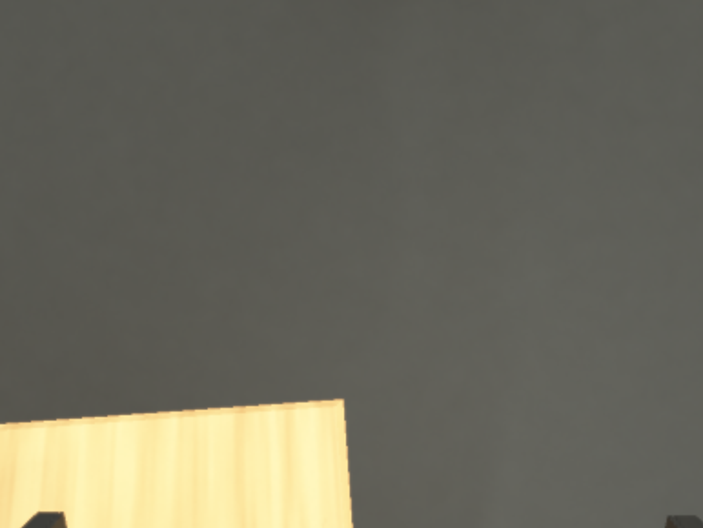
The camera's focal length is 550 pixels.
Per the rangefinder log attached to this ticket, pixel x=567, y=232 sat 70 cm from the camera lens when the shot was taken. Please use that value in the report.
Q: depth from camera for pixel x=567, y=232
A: 70 cm
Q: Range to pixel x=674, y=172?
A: about 73.5 cm
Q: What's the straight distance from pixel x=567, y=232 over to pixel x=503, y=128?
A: about 16.8 cm
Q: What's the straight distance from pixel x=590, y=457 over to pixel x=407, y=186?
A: about 39.4 cm
